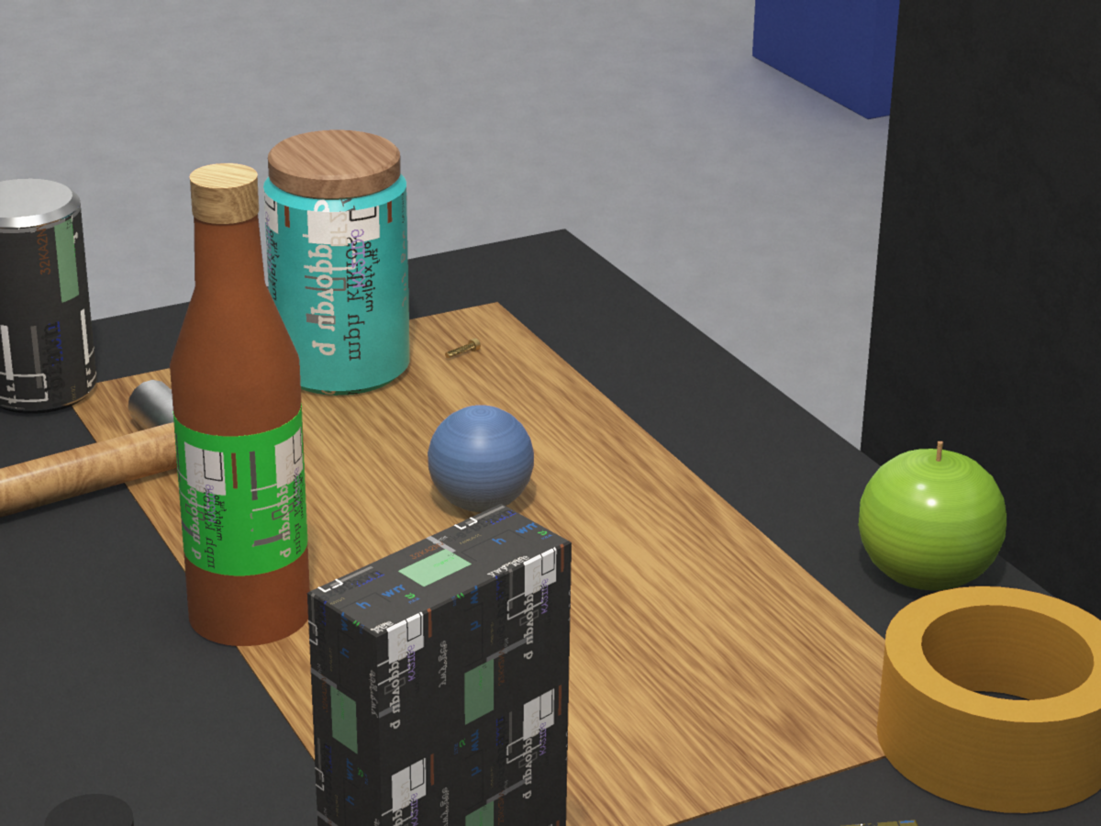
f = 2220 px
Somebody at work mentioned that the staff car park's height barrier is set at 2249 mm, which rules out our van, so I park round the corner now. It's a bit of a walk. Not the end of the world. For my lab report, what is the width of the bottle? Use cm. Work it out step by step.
Depth ~ 102.9 cm
Edge pixels: (172, 407), (301, 401)
Size in the image = sqrt((301 - 172)**2 + (407 - 401)**2) = 129 px
Actual size = depth * size in the image / focal length = 102.9 * 129 / 2220 = 6.0 cm
